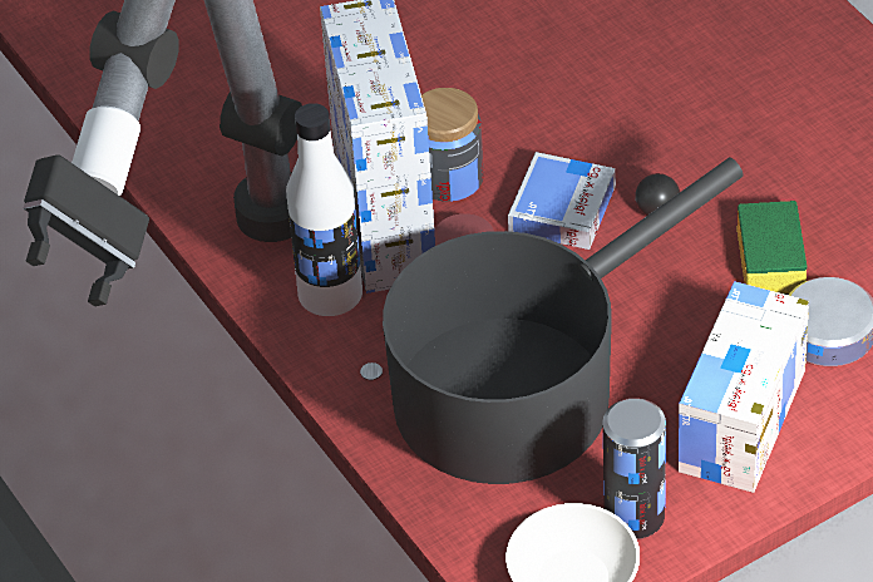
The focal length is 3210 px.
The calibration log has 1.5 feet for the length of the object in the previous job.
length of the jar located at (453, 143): 0.3 feet
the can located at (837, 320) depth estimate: 9.5 feet
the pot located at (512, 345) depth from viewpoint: 9.6 feet
